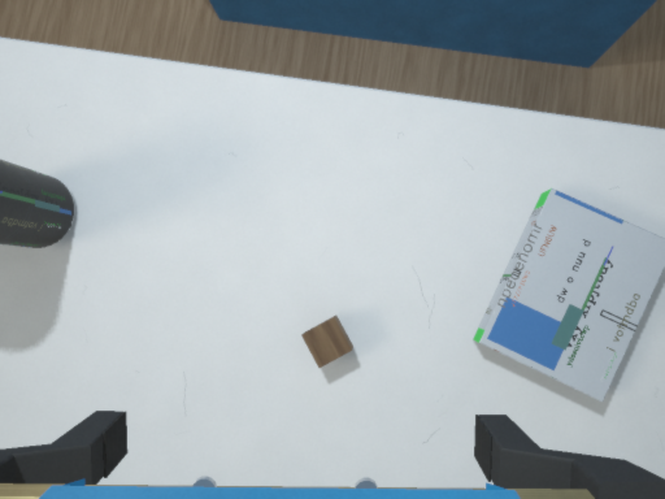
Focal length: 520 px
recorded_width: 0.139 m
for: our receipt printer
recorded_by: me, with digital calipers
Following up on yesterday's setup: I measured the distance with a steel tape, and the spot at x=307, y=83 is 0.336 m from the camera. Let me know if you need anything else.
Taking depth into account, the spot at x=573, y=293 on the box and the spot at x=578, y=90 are 0.716 m apart.
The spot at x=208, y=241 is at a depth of 0.334 m.
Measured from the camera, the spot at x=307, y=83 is 0.336 m away.
